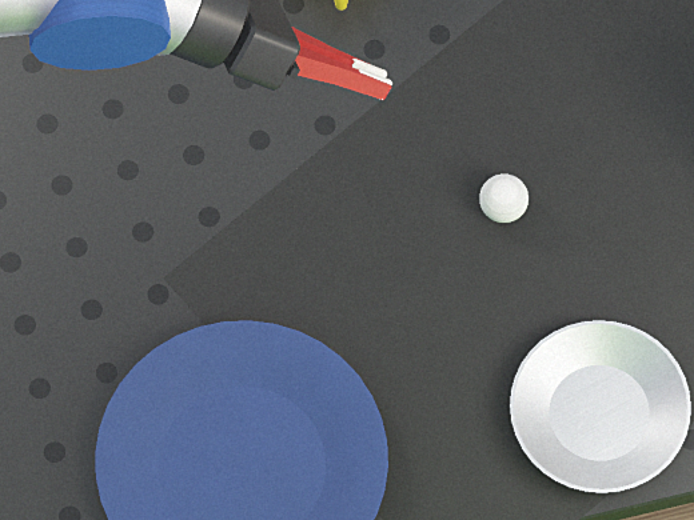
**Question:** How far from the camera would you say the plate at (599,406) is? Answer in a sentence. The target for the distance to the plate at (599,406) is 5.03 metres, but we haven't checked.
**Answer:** I'd estimate 3.69 metres.

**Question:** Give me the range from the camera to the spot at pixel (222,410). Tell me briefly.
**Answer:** Approximately 3.69 metres.

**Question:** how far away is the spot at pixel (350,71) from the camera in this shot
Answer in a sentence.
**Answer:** The camera is 3.4 metres from the spot at pixel (350,71).

